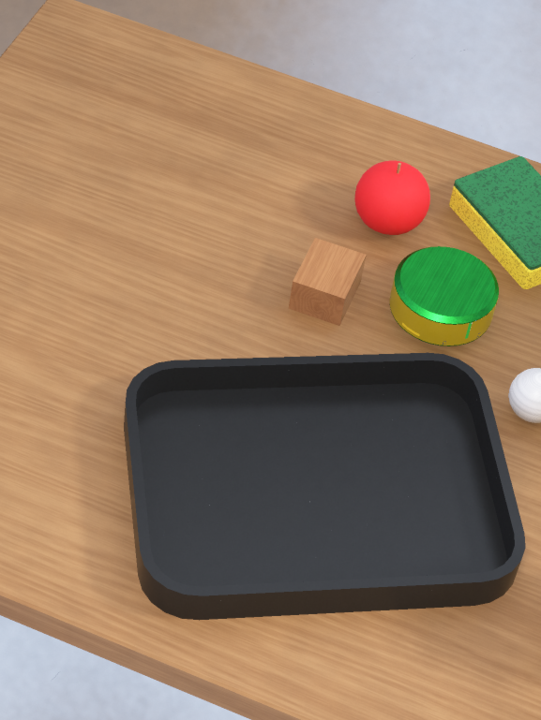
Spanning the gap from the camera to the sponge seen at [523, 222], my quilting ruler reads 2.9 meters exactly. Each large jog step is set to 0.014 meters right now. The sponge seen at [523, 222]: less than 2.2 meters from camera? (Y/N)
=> N
